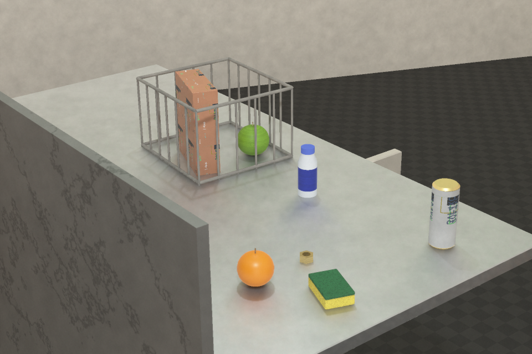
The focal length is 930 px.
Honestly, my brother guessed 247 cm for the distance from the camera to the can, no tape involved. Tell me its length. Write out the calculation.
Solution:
Depth ≈ 180.8 cm
Endpoints: (441, 249), (446, 178)
Apparent size = √((446 − 441)² + (249 − 178)²) = 71 px
Actual size = depth × apparent size / focal length = 180.8 × 71 / 930 = 13.8 cm
